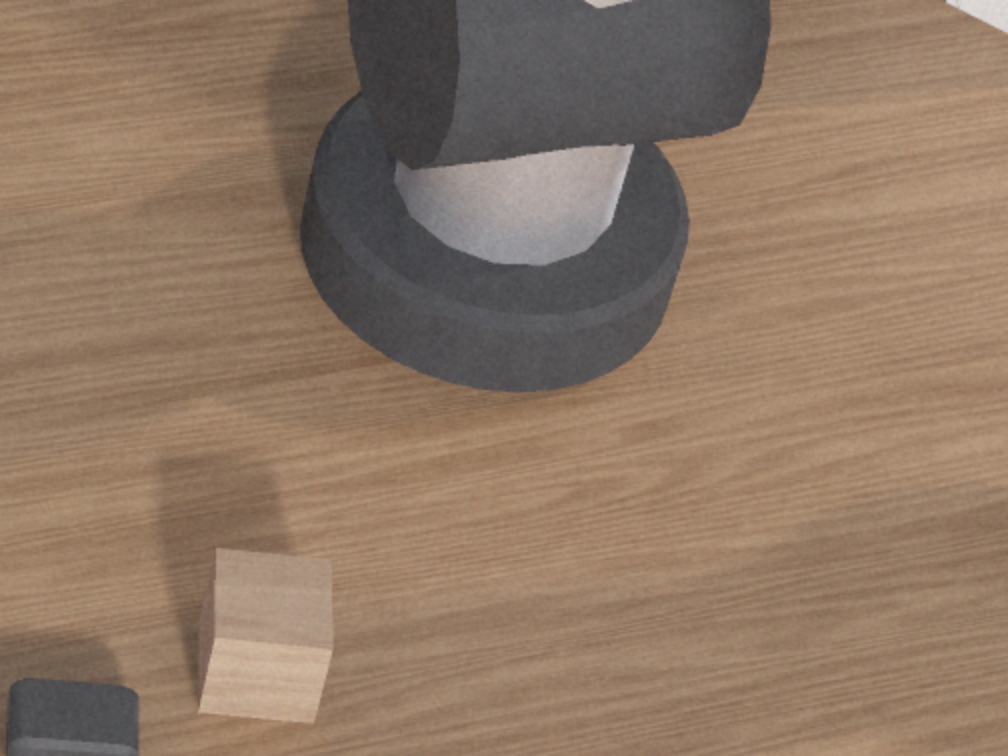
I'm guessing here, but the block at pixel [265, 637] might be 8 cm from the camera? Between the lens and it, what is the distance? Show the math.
Real size ≈ 3.9 cm
Edge pixels: (198, 629), (333, 642)
Apparent size = sqrt((333 - 198)^2 + (642 - 629)^2) = 136 px
Focal length ≈ 4420 px
Depth = focal length * real size / apparent size = 4420 * 3.9 / 136 = 126.8 cm
